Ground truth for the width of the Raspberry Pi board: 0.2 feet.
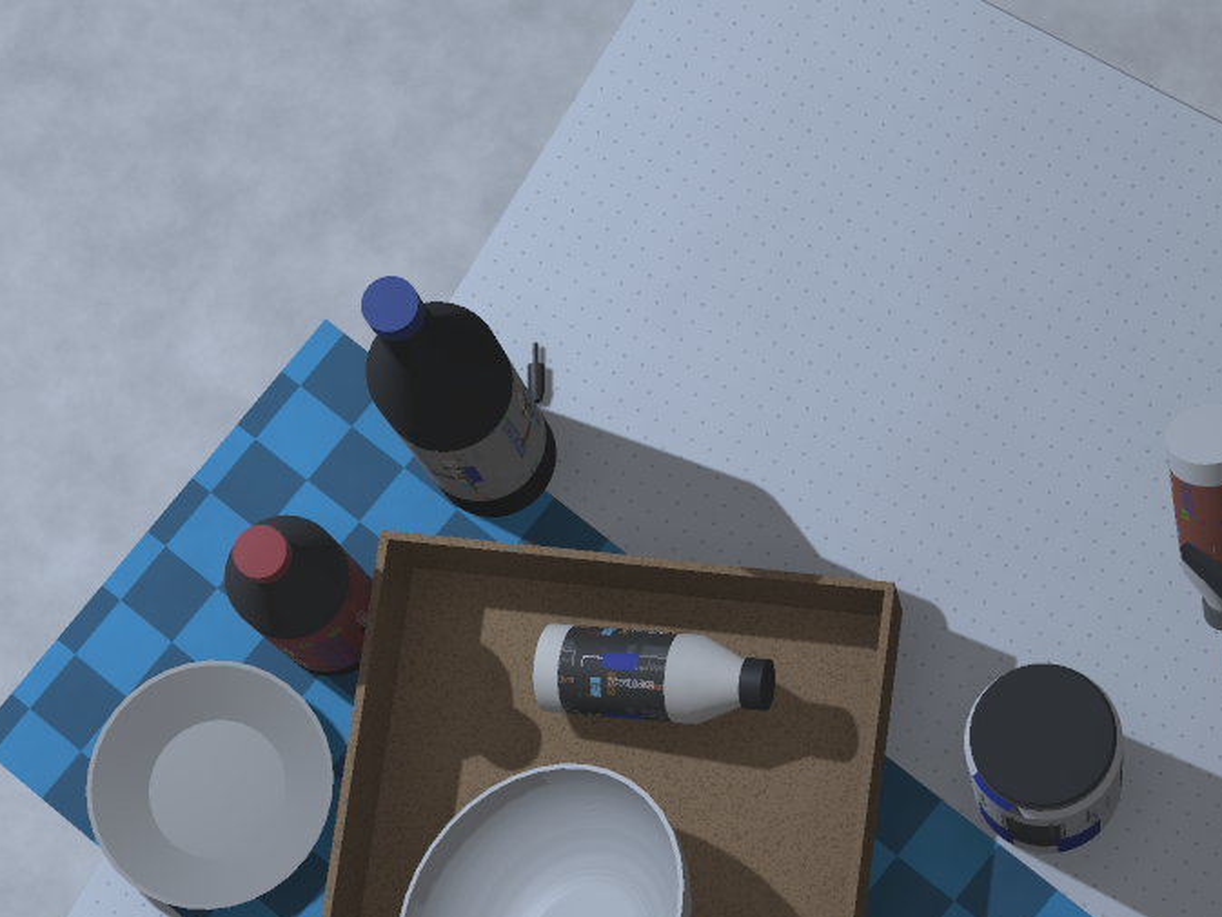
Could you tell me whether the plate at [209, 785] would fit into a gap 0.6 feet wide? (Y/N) Y
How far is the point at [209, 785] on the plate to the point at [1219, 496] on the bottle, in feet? roughly 2.1 feet
